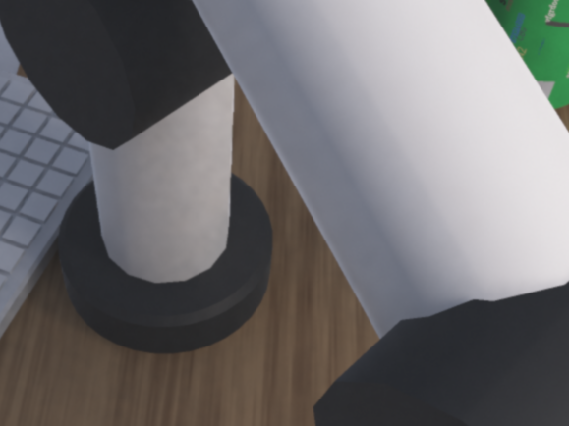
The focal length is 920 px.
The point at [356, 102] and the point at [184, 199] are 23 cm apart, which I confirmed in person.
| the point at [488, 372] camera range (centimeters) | 20.9 |
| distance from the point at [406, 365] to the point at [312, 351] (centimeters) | 32.4 |
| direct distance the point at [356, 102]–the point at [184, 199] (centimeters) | 23 |
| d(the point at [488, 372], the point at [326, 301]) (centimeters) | 35.2 |
